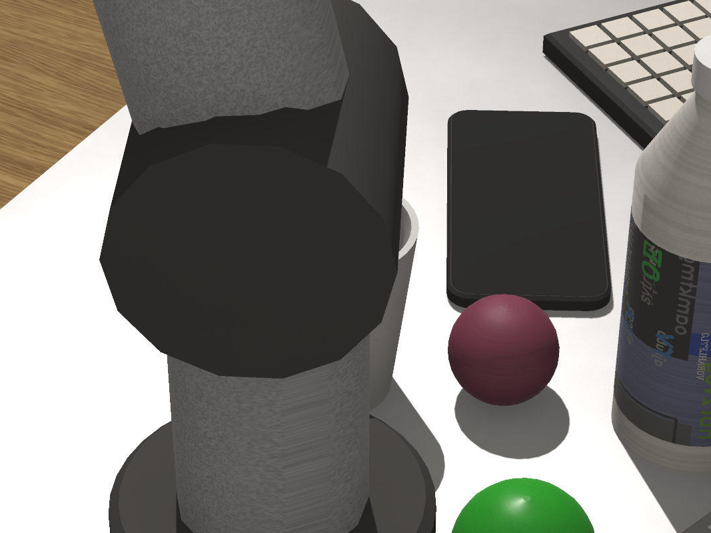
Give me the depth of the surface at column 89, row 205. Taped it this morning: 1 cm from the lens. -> It looks closer to 1.006 m, so I'd double-check that 1 cm.
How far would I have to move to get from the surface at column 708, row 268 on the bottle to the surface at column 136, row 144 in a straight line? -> ~0.237 m
